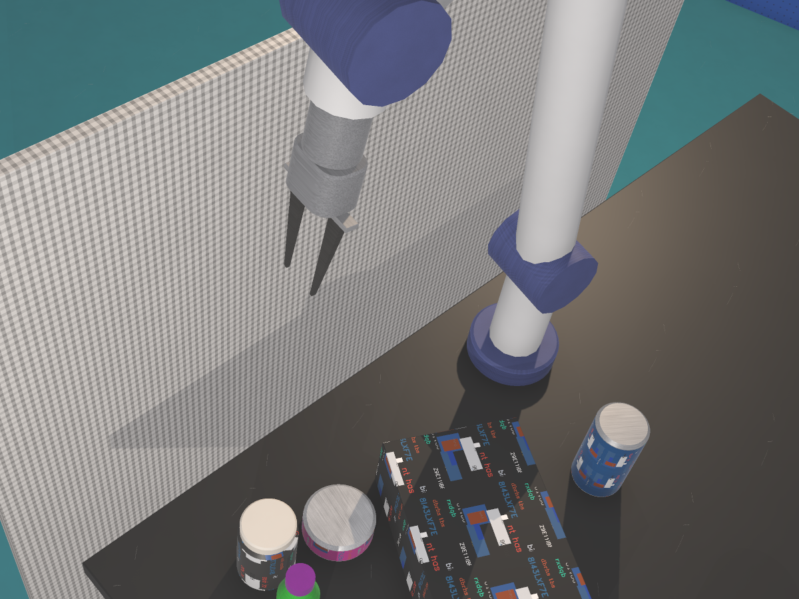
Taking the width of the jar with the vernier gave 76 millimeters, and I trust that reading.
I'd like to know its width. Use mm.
It's 76 millimeters, as stated.

